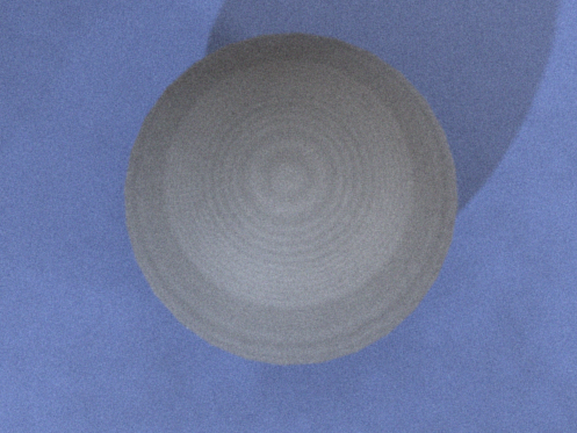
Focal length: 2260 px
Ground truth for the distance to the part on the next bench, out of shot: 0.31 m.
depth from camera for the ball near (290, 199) Estimated at 0.342 m.
